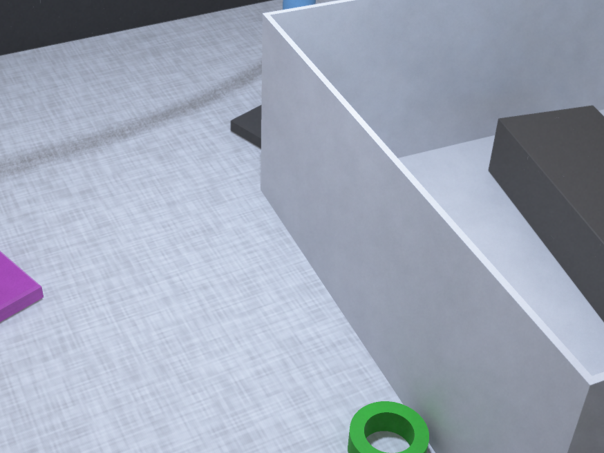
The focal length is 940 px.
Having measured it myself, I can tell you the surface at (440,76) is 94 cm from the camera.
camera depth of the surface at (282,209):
89.1 cm
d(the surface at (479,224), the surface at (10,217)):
44.9 cm
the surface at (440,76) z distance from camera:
94 cm
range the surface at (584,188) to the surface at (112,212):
44 cm
